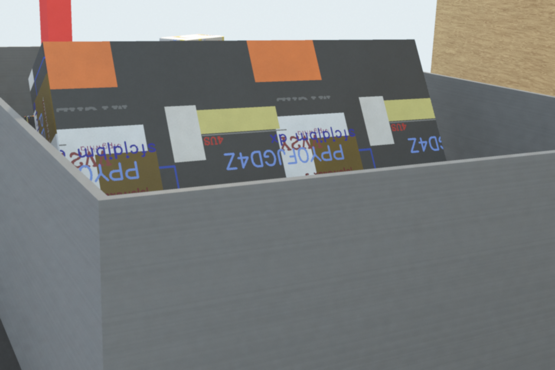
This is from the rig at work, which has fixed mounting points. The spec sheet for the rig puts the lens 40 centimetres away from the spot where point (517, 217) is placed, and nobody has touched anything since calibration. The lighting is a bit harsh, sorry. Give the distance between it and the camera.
40 centimetres
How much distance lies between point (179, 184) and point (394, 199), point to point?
20.6 centimetres
